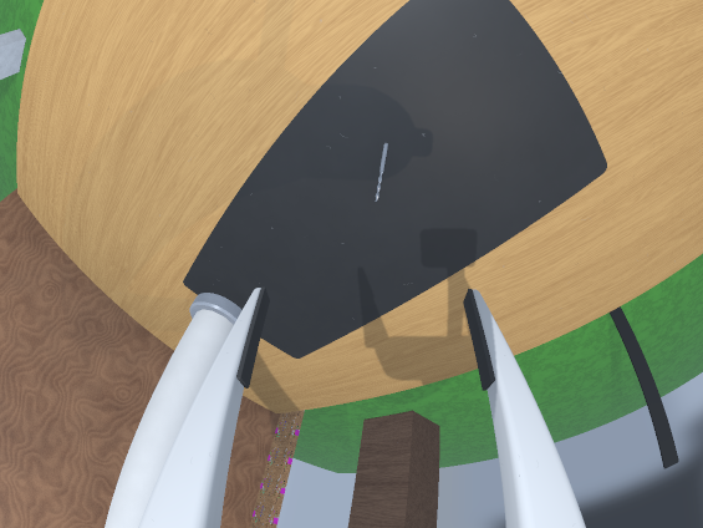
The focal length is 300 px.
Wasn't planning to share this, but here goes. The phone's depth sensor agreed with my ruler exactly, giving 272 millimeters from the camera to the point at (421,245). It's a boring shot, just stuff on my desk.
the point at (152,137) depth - 233 millimeters
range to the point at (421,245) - 272 millimeters
